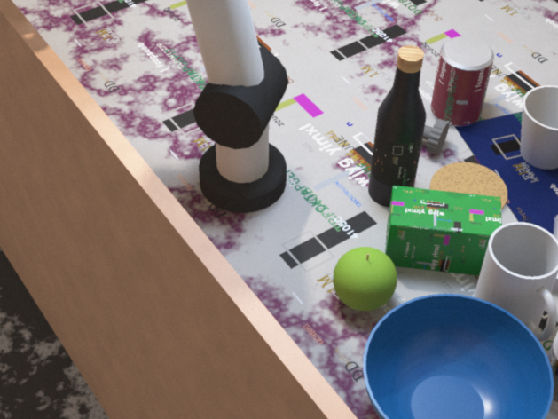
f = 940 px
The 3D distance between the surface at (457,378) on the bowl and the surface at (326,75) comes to 55cm.
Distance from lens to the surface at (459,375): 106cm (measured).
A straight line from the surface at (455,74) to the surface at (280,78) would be 27cm long.
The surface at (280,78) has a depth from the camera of 115cm.
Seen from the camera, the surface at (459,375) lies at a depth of 106cm.
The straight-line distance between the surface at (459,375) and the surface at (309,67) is 57cm.
